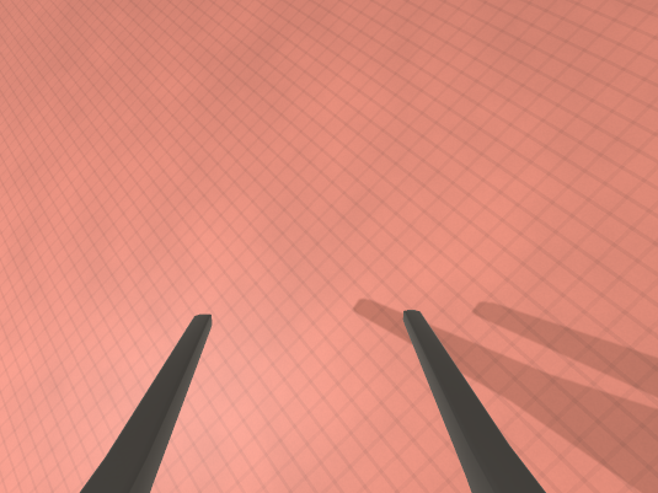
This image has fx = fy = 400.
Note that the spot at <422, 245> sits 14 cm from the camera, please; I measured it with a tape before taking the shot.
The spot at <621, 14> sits 14 cm from the camera.
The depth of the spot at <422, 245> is 14 cm.
